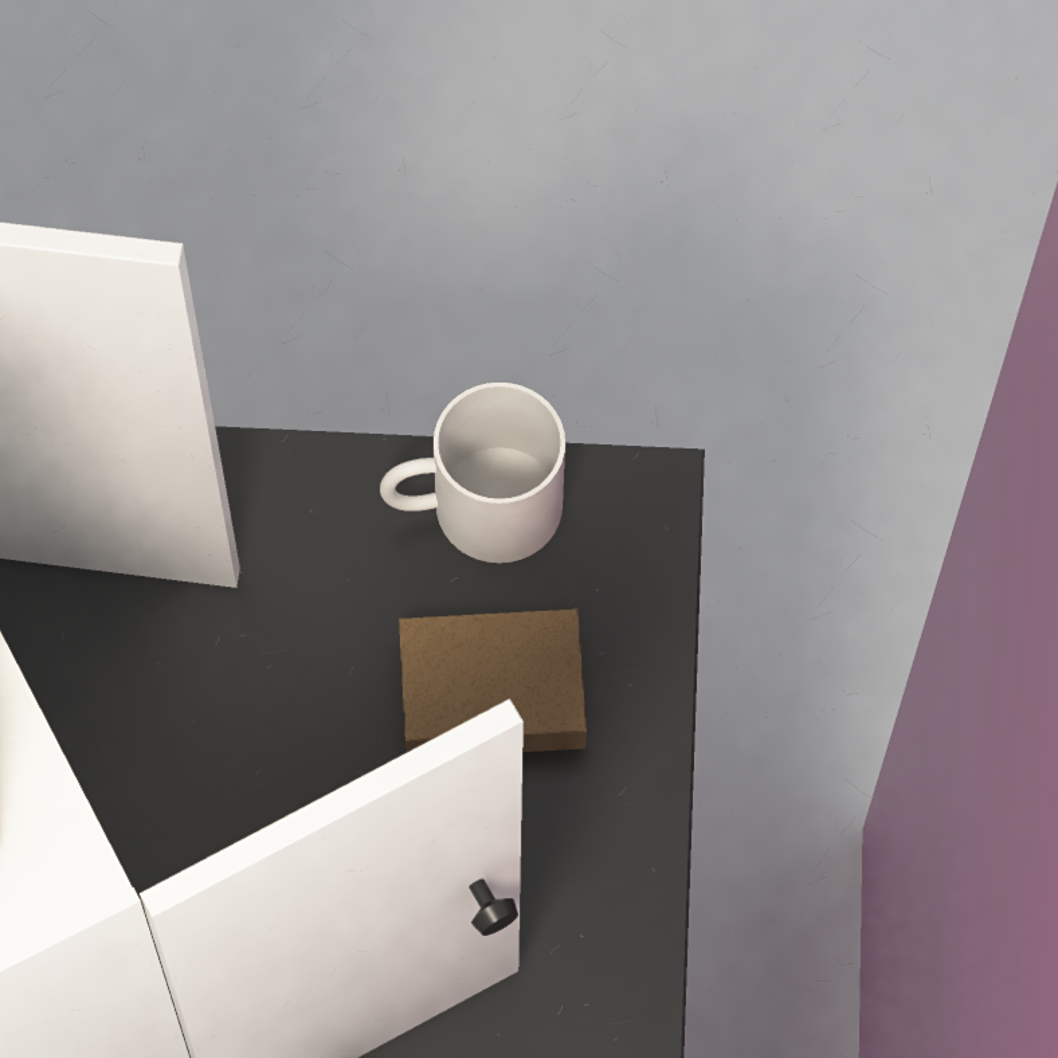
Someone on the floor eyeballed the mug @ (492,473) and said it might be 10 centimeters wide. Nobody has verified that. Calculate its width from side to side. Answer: Close to 11 centimeters.
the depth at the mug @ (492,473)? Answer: The camera is 247 centimeters from the mug @ (492,473).
